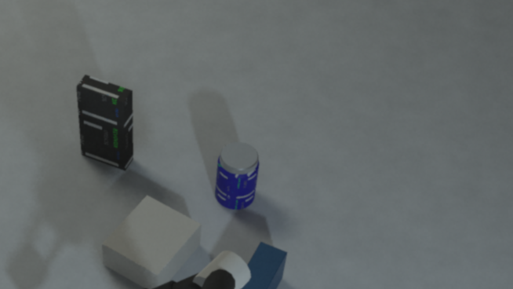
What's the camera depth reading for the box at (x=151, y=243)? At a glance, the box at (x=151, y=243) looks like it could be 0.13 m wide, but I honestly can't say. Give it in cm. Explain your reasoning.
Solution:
True span: about 12.9 cm
Endpoints: (124, 220), (179, 267)
Apparent span = sqrt((179 - 124)^2 + (267 - 220)^2) = 72 px
Focal length: about 970 px
Distance = focal length * true span / apparent span = 970 * 12.9 / 72 = 173.8 cm
